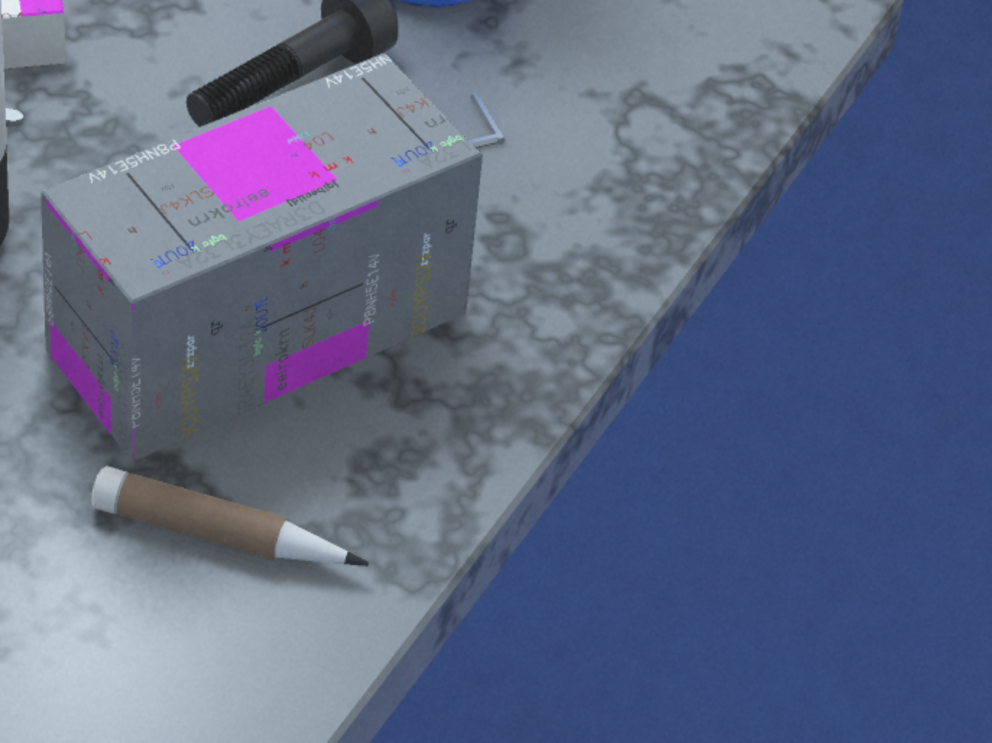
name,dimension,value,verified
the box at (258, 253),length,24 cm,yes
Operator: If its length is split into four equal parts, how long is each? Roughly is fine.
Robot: 6 cm.
